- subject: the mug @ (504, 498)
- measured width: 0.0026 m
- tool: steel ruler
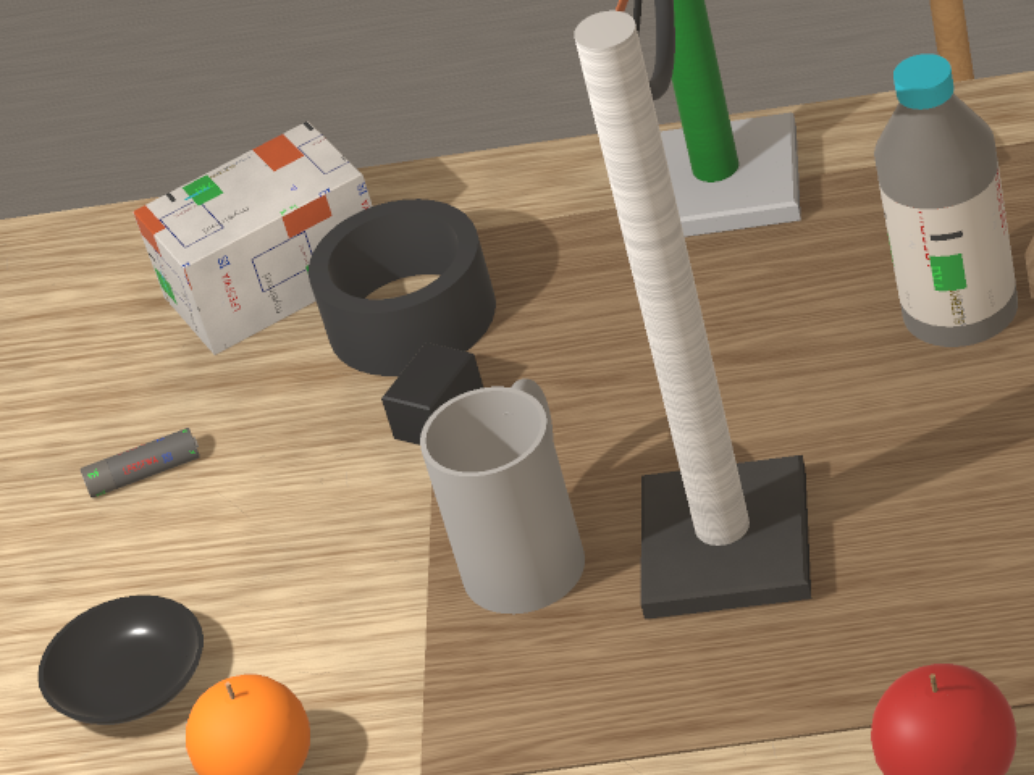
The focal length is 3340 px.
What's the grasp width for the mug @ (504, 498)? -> 0.0026 m can't be right. It looks like about 0.07 m.
